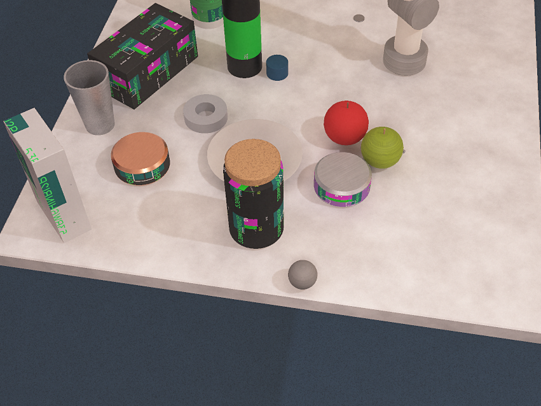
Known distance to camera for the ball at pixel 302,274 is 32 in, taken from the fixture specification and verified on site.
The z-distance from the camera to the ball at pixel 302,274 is 32 in.
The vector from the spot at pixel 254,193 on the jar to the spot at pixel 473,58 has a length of 18.2 in.
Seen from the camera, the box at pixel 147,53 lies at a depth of 39.2 in.
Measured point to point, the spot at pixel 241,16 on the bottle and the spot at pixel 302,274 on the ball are 14.3 in apart.
